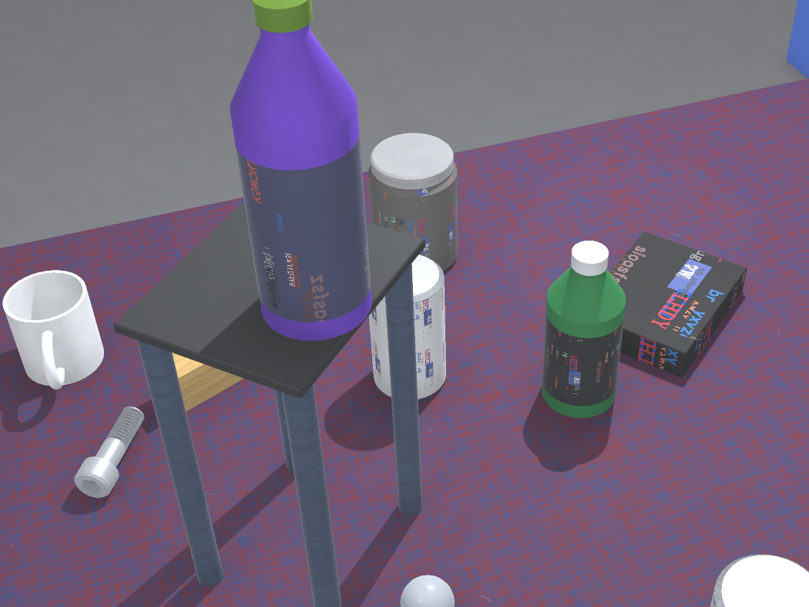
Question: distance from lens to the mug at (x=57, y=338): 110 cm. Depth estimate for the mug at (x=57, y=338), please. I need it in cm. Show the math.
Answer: Distance ≈ 110.0 cm (from the question)
So the depth is 110.0 cm.
